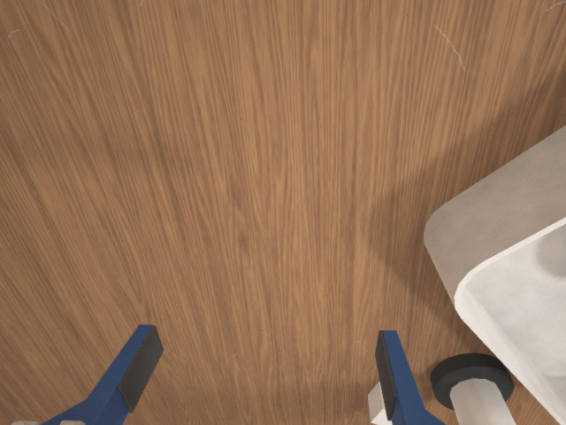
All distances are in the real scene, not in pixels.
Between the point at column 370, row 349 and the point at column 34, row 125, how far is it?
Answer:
A straight line from the point at column 34, row 125 to the point at column 370, row 349 would be 40.7 centimetres long.
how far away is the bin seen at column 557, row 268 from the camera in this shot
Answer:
The distance between the lens and the bin seen at column 557, row 268 is 27.1 centimetres.
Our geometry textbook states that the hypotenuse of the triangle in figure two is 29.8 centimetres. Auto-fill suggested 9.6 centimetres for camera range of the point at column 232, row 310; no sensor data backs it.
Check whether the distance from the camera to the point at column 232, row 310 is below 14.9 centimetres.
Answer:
No.
